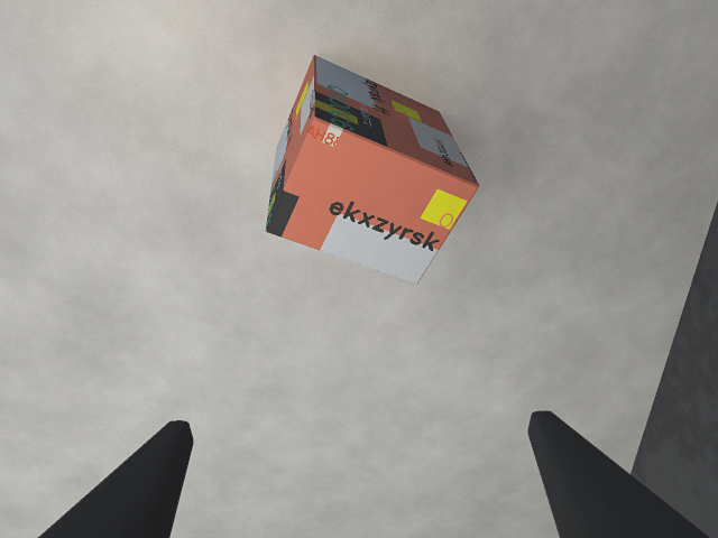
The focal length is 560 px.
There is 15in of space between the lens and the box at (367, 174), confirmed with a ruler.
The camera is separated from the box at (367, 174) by 15in.
